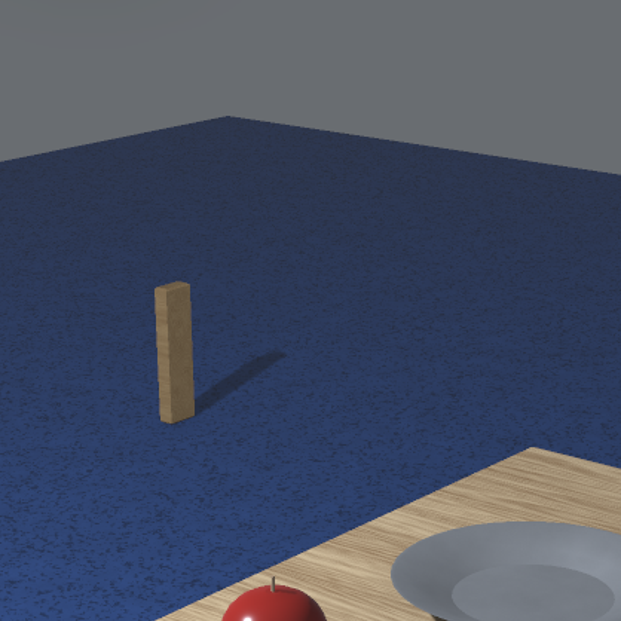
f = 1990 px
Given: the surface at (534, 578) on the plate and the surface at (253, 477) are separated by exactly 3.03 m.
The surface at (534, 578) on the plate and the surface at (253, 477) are 3.03 m apart.
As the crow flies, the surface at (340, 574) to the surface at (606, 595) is 0.24 m.
